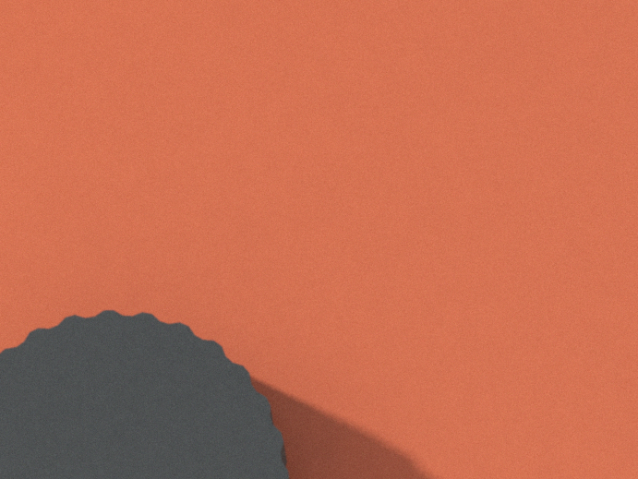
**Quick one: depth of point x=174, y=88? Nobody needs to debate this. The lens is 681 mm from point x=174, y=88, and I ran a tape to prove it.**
681 mm

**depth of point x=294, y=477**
670 mm

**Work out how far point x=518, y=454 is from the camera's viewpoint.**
671 mm

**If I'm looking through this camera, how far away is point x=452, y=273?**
675 mm

